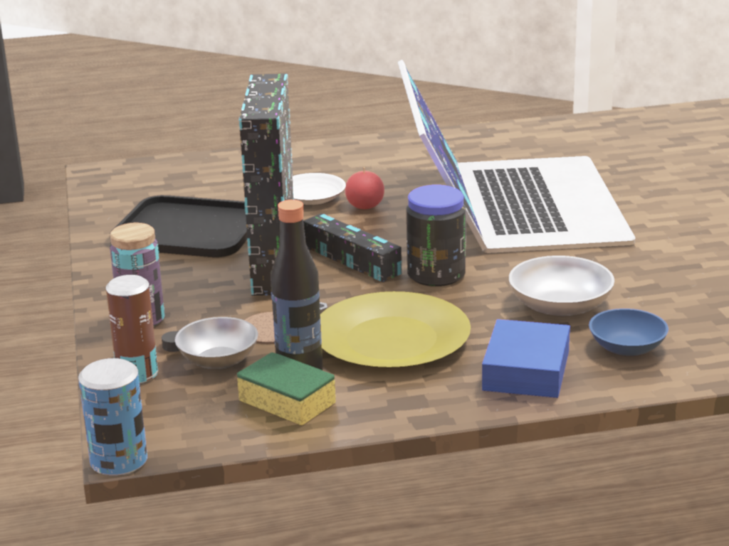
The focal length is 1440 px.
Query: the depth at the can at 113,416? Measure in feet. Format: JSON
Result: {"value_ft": 5.3}
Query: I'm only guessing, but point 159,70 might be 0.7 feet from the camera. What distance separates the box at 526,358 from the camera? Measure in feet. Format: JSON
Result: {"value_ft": 5.9}
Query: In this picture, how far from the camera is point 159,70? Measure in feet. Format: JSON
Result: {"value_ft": 18.8}
